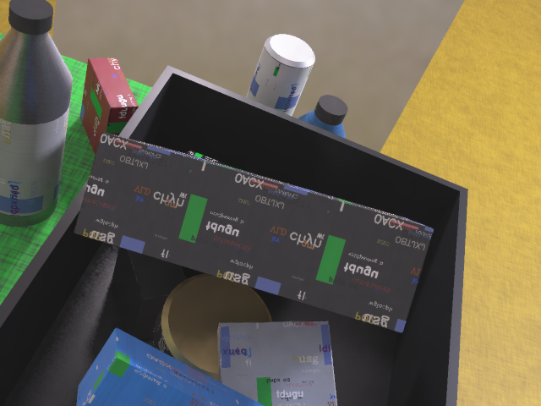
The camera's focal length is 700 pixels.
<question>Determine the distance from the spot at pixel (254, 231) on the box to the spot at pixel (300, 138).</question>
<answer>24.3 centimeters</answer>
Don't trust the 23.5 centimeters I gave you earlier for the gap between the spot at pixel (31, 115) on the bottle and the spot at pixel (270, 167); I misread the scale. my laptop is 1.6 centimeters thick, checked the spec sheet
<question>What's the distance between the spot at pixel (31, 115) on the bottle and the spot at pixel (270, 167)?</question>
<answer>23.7 centimeters</answer>
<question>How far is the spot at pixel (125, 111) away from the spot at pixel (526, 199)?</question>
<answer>163.8 centimeters</answer>
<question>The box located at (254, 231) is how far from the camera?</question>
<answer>42 centimeters</answer>
